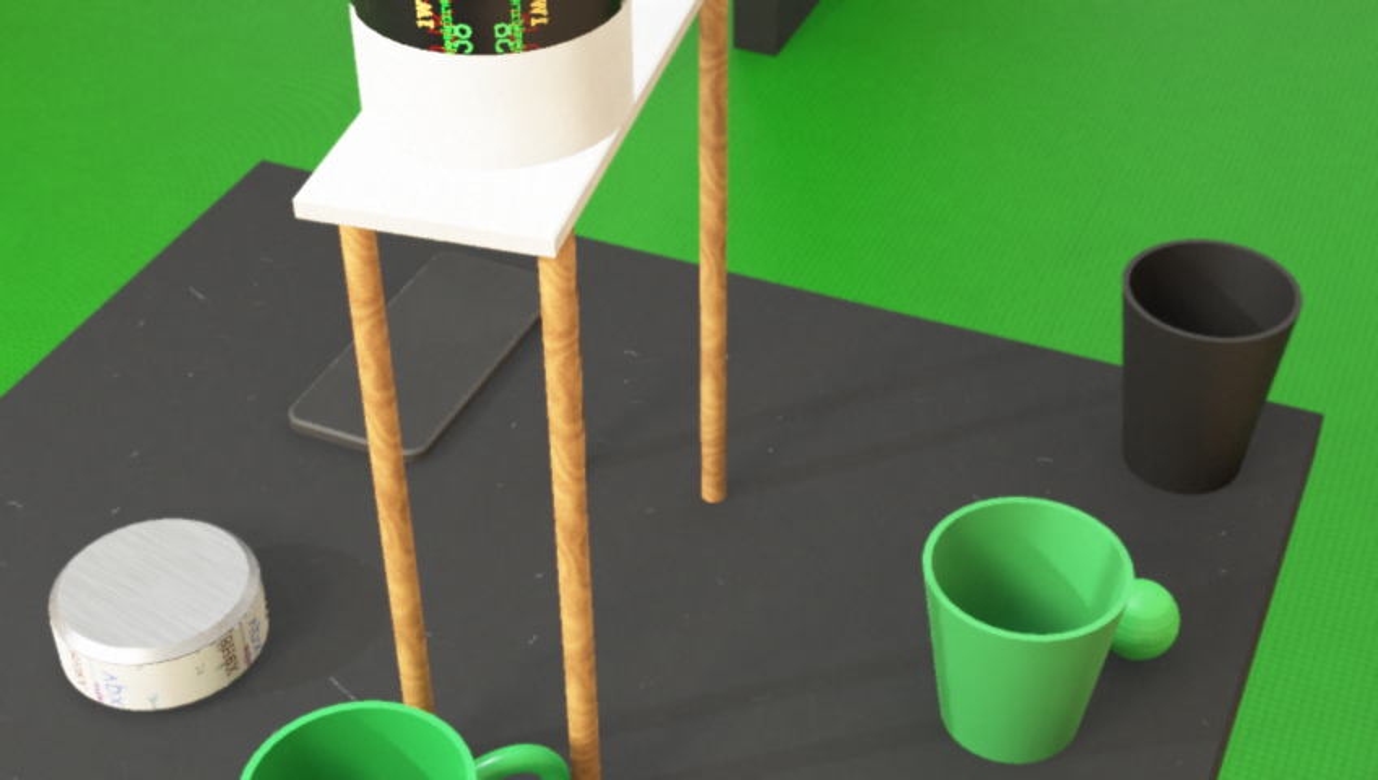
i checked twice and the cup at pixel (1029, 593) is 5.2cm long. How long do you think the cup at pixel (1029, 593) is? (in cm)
5.2
